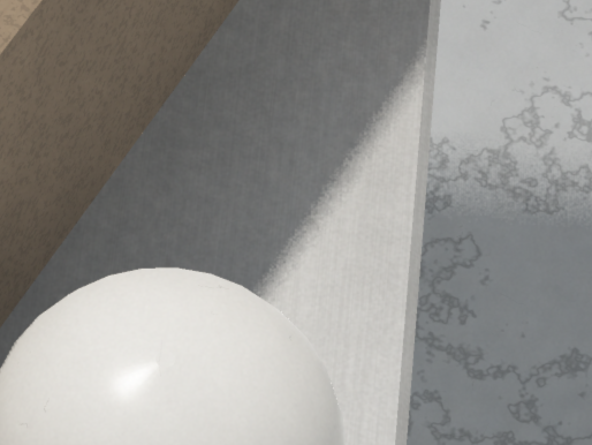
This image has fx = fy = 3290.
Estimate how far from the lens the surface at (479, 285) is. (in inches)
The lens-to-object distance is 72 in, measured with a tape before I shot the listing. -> 72
